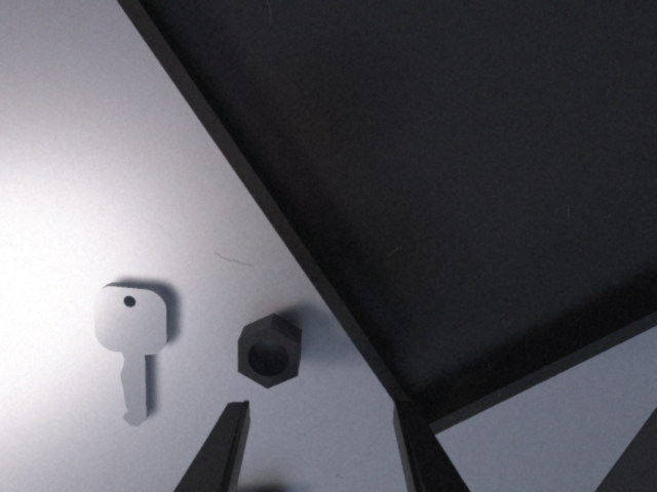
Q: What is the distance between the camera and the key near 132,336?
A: The key near 132,336 has a depth from the camera of 15 cm.
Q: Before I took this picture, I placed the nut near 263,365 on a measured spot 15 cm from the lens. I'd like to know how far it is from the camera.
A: The range from the camera to the nut near 263,365 is 15 cm.
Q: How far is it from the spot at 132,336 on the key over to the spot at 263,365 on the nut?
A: Measured point to point, the spot at 132,336 on the key and the spot at 263,365 on the nut are 4 cm apart.
